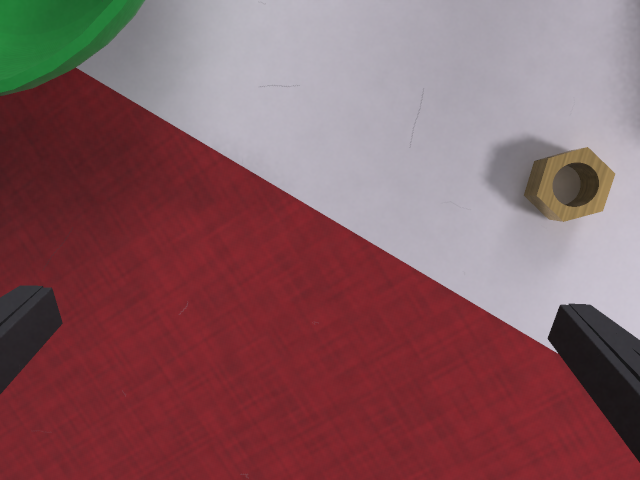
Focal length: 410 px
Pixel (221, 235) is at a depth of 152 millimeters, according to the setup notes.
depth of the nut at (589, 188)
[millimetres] 132 millimeters.
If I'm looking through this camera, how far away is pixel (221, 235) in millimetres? 152 millimeters.
